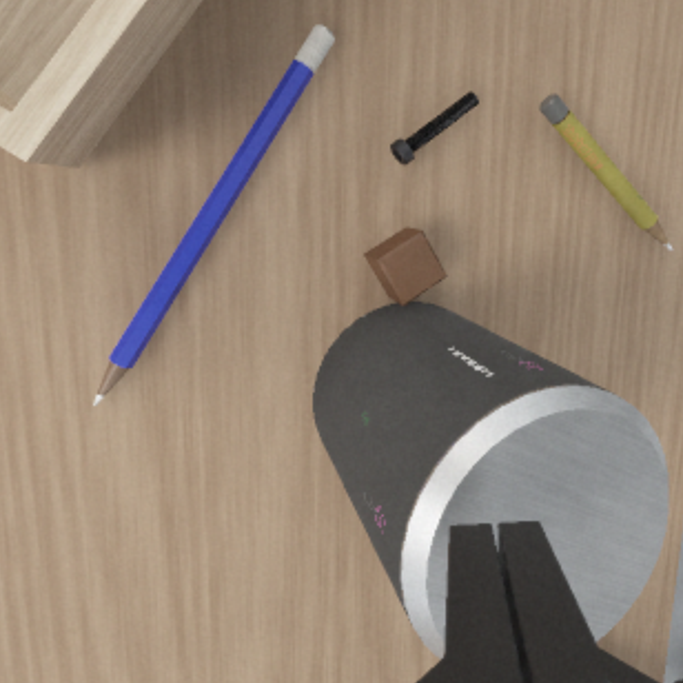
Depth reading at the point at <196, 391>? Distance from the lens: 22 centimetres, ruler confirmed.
22 centimetres.
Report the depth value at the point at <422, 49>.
About 20.4 centimetres.
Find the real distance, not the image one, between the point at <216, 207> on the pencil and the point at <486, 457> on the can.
About 12.5 centimetres.
